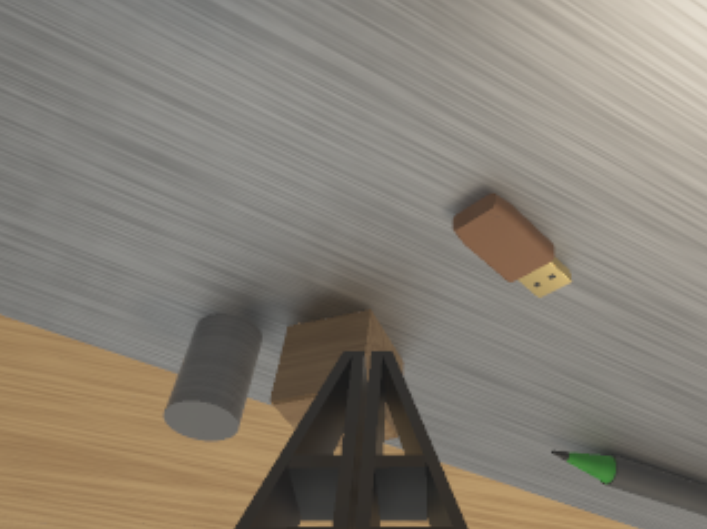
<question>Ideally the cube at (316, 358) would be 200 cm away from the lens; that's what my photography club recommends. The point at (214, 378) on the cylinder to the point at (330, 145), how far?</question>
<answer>about 8.4 cm</answer>
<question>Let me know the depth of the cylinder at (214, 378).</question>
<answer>about 21.6 cm</answer>
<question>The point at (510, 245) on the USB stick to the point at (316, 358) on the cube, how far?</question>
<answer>about 7.1 cm</answer>
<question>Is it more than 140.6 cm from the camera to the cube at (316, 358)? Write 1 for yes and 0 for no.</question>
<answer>0</answer>
